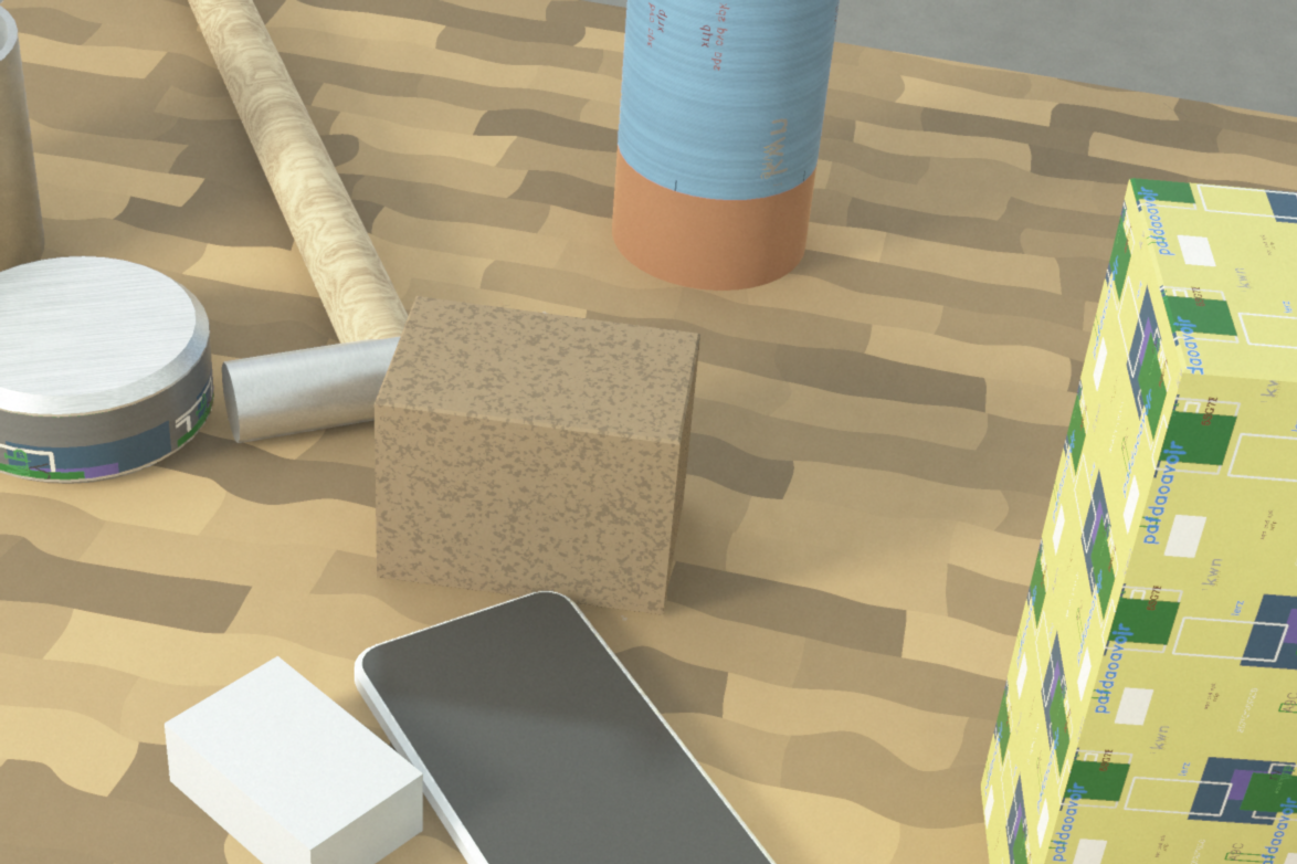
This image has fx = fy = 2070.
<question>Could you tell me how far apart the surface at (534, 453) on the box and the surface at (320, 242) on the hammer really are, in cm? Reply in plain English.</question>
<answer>From the surface at (534, 453) on the box to the surface at (320, 242) on the hammer it is 17.9 centimeters.</answer>
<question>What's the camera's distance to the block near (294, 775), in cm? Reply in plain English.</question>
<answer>Along the camera's viewing axis, the block near (294, 775) is 54.2 centimeters out.</answer>
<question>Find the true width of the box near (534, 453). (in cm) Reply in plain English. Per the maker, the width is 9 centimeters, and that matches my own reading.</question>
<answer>The width across the box near (534, 453) works out to 9 centimeters.</answer>
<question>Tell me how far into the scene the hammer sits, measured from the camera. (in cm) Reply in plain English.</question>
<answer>In camera coordinates, the hammer has a depth of 73.1 centimeters.</answer>
